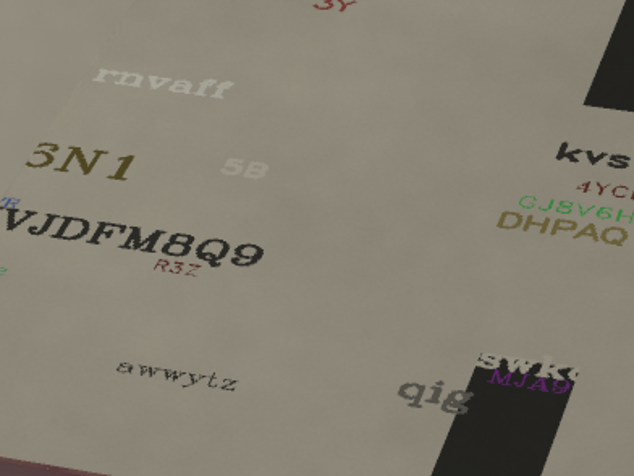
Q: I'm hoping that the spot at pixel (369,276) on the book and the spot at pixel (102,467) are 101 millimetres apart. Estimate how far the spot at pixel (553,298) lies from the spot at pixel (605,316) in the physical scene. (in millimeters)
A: That's roughly 11 millimetres.
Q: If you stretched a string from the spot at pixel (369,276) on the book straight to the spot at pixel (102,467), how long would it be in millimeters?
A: It comes to 78 millimetres.
